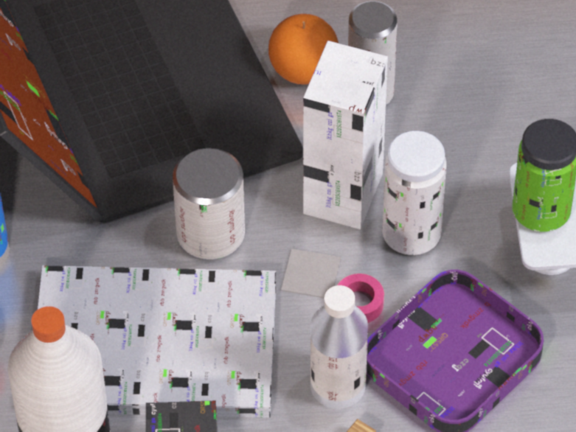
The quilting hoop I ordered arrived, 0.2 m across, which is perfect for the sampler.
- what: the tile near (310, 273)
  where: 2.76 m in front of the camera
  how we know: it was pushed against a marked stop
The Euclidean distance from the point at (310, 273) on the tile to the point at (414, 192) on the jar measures 0.16 m.
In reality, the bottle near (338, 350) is 0.06 m wide.
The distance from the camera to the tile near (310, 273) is 2.76 m.
